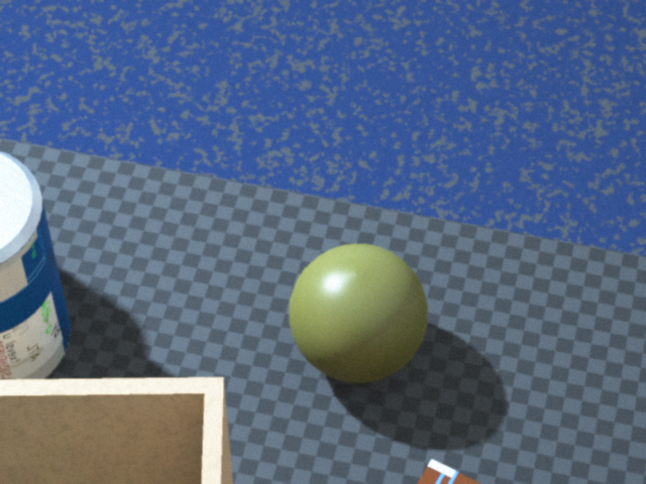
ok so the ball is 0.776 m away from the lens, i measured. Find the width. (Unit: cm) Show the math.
Distance from the camera ≈ 77.6 cm (given)
Edges: (289, 313), (427, 313)
Apparent size = 427 − 289 = 138 px
Focal length ≈ 1650 px
Real size = distance from the camera × apparent size / focal length = 77.6 × 138 / 1650 = 6.5 cm
